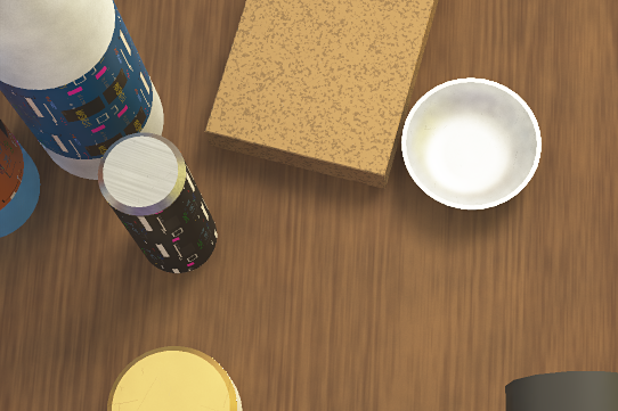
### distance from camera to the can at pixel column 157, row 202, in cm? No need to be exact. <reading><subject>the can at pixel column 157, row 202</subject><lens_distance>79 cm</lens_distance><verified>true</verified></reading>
79 cm

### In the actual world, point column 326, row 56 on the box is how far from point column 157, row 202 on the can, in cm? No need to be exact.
20 cm

